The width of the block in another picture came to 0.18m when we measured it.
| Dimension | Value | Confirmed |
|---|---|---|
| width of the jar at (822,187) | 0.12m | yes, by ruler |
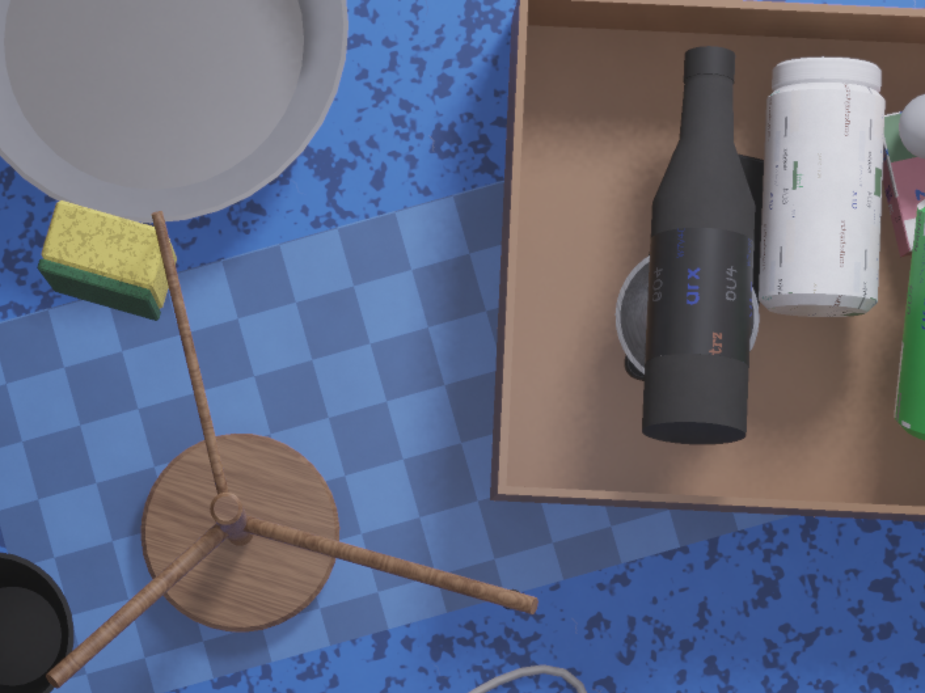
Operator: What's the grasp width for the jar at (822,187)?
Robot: 0.12m wide.
